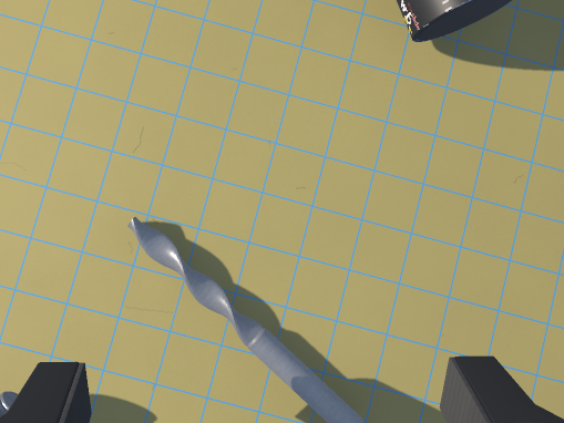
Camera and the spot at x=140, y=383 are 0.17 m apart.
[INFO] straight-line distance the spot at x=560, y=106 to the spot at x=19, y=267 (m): 0.18
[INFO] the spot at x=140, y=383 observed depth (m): 0.17
